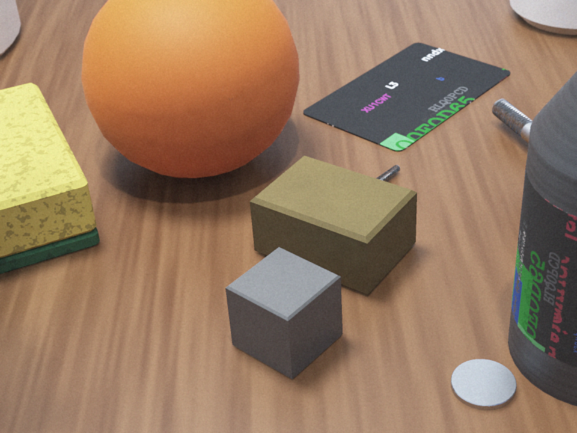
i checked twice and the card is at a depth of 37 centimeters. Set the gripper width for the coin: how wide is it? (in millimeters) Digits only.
16
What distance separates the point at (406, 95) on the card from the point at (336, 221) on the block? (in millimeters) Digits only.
113
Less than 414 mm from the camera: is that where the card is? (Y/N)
Y
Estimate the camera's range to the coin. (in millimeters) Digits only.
245
